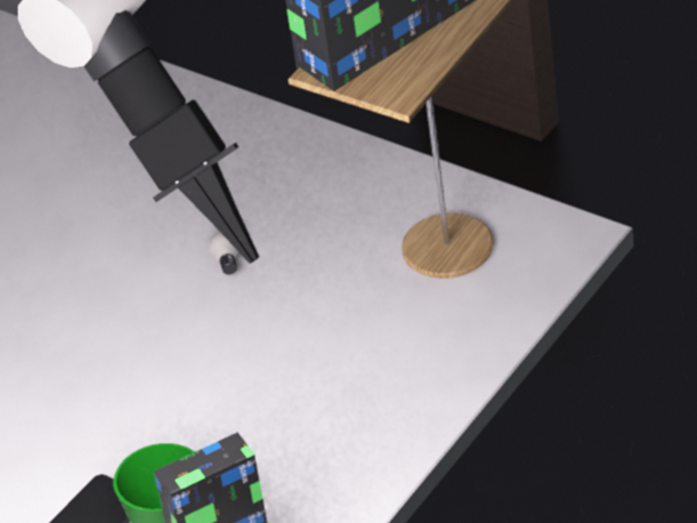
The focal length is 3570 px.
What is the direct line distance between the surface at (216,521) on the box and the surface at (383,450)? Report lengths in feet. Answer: 0.8 ft.
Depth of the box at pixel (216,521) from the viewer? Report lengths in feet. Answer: 11.1 ft.
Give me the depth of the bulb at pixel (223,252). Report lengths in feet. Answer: 12.4 ft.
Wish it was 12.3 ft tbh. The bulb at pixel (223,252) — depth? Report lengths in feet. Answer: 12.4 ft.
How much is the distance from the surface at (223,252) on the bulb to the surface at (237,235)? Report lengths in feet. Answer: 1 ft.
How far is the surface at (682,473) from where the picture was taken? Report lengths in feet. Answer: 15.6 ft.
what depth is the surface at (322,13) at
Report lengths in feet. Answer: 11.3 ft.
